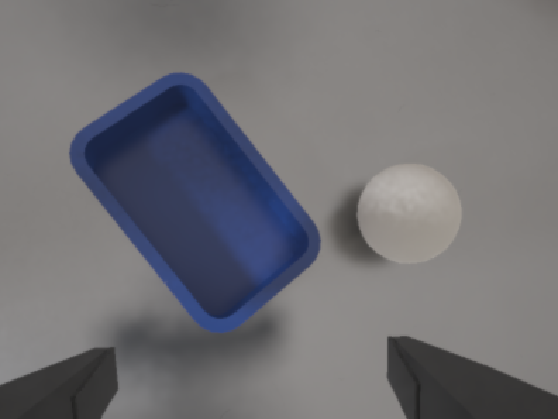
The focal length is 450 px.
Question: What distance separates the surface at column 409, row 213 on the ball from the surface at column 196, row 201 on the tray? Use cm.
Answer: 11.8 centimetres

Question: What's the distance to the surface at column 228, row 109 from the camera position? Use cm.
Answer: 27.5 centimetres

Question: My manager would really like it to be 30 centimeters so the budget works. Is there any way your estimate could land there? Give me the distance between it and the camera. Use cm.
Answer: 27.5 centimetres

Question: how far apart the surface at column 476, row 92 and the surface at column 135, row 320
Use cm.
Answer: 26.7 centimetres

